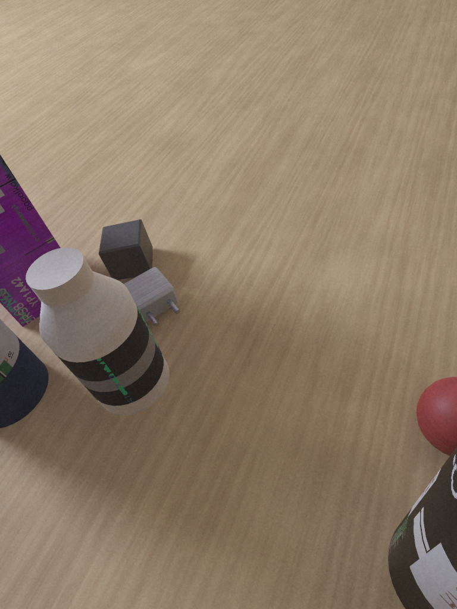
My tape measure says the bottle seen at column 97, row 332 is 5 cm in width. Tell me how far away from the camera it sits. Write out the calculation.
Real size ≈ 5.0 cm (your figure)
Opposite edges: (62, 361), (132, 298)
Size in pixels = √((132 - 62)² + (361 - 298)²) = 94 px
Focal length ≈ 400 px
Distance = focal length × real size / size in pixels = 400 × 5.0 / 94 = 21.3 cm
